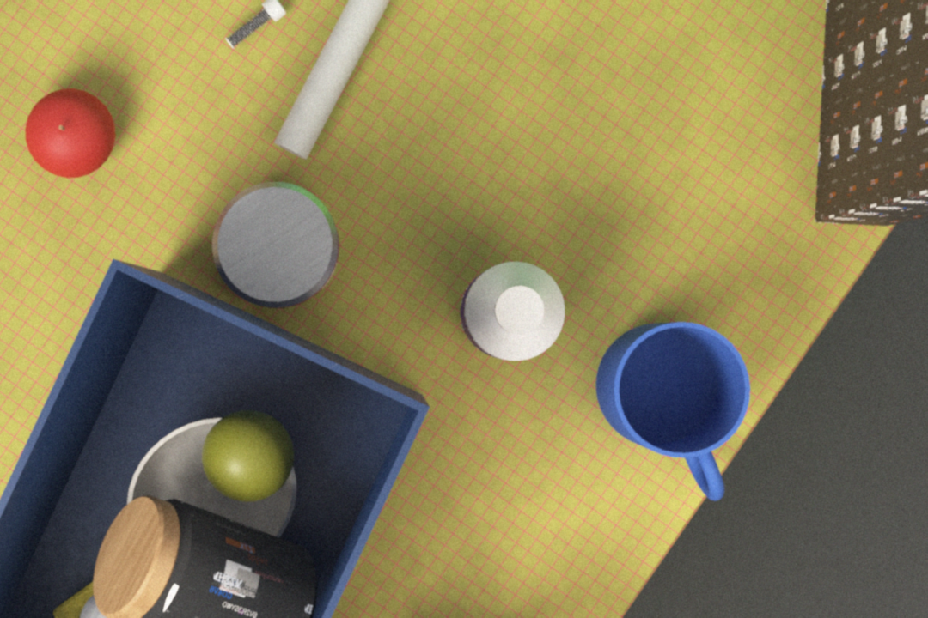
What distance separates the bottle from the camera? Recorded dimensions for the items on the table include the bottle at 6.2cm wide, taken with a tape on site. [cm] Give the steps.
Actual size ≈ 6.2 cm, as given
Endpoints: (460, 311), (564, 311)
Size in the image = 564 - 460 = 104 px
Focal length ≈ 1870 px
Depth = focal length · actual size / size in the image = 1870 · 6.2 / 104 = 111.5 cm
